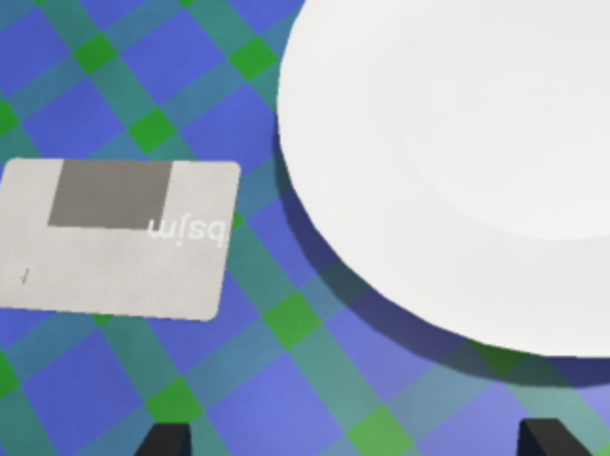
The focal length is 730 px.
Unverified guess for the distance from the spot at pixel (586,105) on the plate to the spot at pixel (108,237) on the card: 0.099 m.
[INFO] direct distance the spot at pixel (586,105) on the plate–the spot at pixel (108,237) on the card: 0.155 m.
